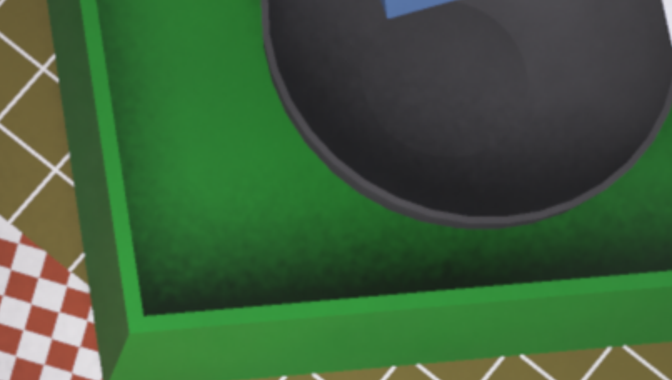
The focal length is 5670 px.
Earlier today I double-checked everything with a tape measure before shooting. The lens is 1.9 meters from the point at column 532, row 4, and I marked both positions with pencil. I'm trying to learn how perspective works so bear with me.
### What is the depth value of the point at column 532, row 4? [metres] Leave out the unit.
1.9

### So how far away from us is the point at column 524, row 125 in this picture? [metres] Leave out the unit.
1.9

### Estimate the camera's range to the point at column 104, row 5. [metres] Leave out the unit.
1.9

